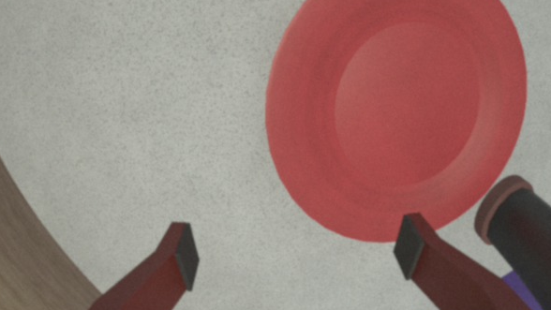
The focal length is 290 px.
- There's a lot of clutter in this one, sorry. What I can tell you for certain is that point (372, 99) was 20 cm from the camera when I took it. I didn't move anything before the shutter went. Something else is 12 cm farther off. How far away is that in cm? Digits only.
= 32
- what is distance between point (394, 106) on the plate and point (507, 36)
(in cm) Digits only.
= 12.3
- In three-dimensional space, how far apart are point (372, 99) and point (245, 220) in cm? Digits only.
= 14.5
